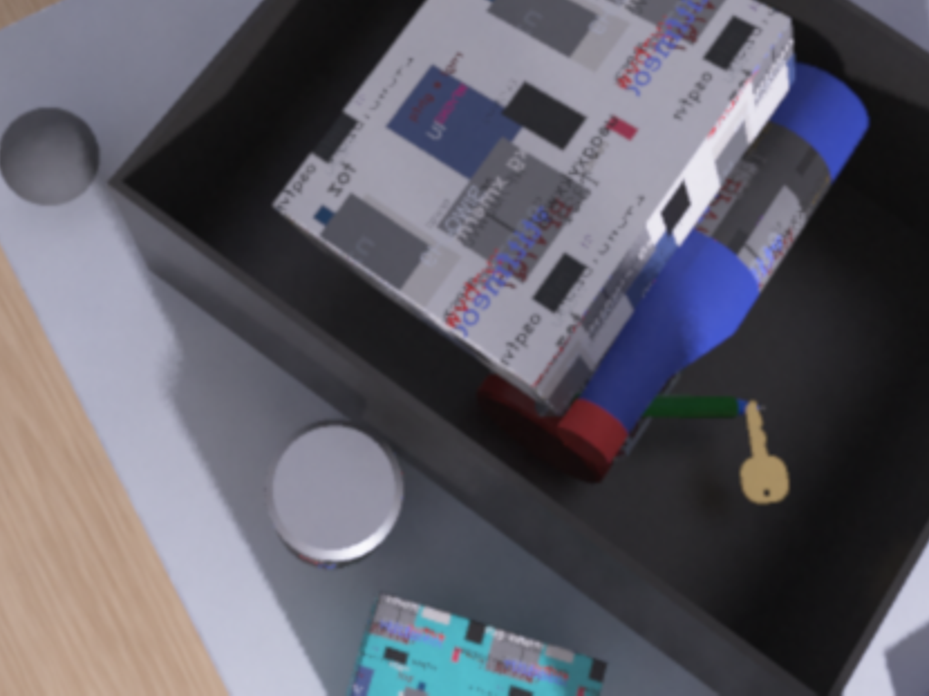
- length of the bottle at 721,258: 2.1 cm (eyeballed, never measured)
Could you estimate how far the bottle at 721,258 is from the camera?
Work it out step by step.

Physical size ≈ 23.3 cm
Edge pixels: (592, 460), (839, 84)
Size in pixels = √((839 - 592)² + (460 - 84)²) = 450 px
Focal length ≈ 1410 px
Depth = focal length × physical size / size in pixels = 1410 × 23.3 / 450 = 73.0 cm
